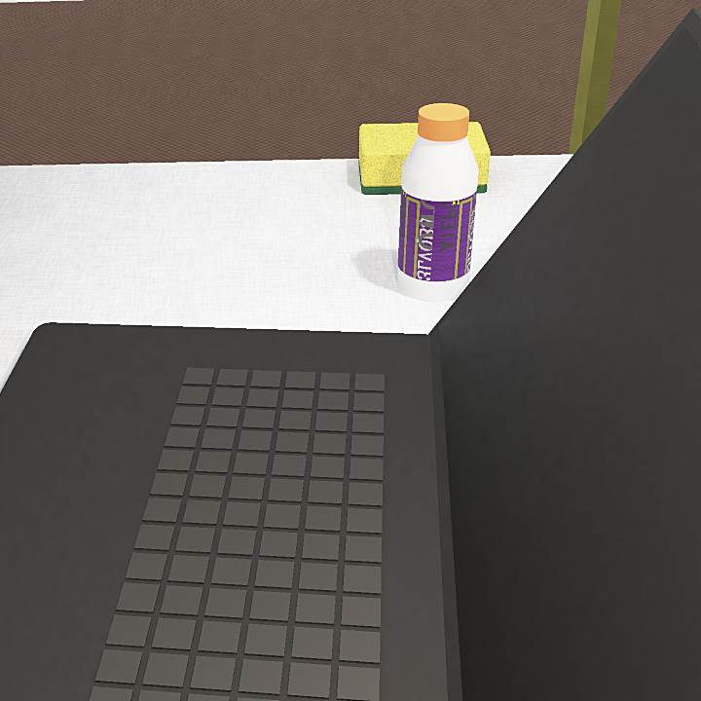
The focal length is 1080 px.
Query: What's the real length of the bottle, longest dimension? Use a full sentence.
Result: The true length of the bottle, not its pixel size, is 123 millimetres.
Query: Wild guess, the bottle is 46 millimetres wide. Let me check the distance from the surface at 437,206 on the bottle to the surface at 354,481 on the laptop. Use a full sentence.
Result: A straight line from the surface at 437,206 on the bottle to the surface at 354,481 on the laptop would be 210 millimetres long.
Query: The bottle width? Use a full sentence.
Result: The true width of the bottle is 45 millimetres.
